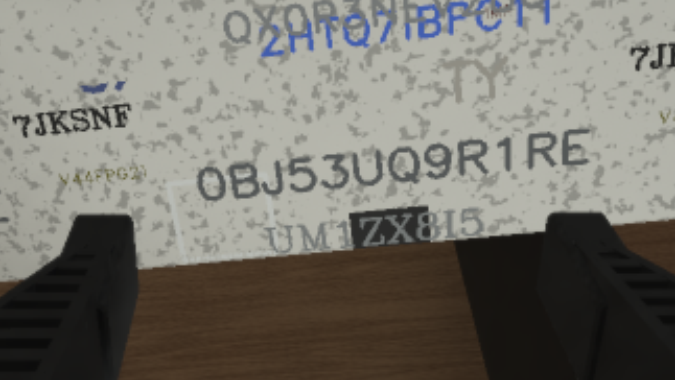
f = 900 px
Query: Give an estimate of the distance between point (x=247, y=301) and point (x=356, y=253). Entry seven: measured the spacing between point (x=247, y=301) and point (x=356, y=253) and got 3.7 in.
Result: 3.7 in
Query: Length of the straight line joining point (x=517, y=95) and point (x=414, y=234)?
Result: 1.7 in
